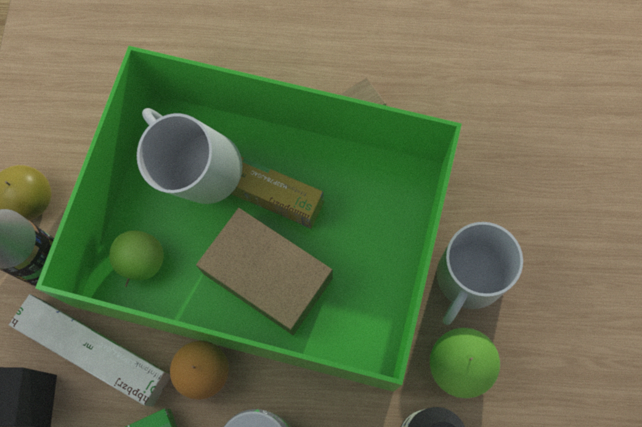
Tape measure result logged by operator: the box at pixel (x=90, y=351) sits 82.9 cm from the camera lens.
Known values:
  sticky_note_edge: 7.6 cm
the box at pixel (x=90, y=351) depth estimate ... 82.9 cm
